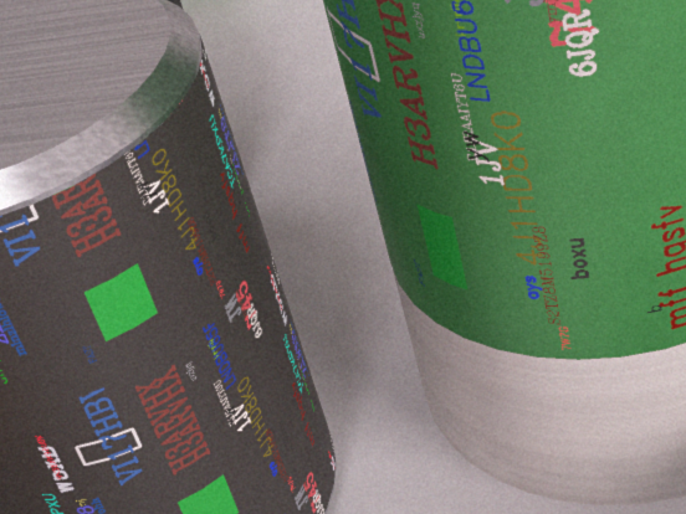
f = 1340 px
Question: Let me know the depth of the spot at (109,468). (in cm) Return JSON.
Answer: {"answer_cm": 23.1}

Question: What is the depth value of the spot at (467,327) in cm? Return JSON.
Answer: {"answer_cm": 24.9}

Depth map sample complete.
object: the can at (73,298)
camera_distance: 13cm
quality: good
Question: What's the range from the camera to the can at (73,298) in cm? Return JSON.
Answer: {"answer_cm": 13}

